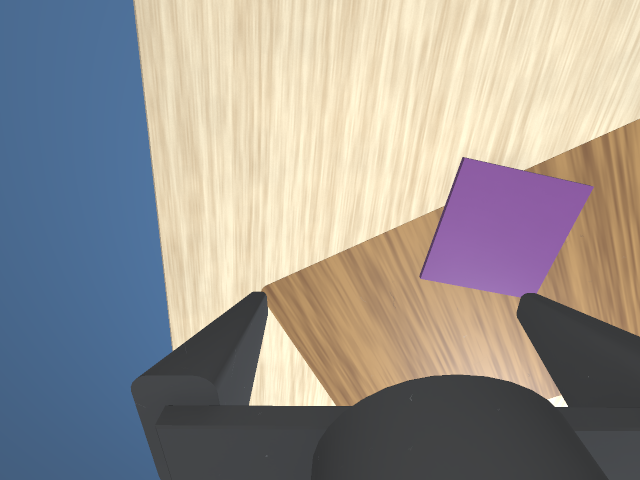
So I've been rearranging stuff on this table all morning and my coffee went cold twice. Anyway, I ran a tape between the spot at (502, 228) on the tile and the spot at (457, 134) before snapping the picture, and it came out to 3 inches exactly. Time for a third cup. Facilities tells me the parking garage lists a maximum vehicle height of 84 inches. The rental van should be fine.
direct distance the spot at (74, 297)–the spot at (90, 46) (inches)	30
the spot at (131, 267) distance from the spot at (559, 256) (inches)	45
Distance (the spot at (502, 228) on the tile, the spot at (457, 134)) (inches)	3
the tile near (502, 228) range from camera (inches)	9
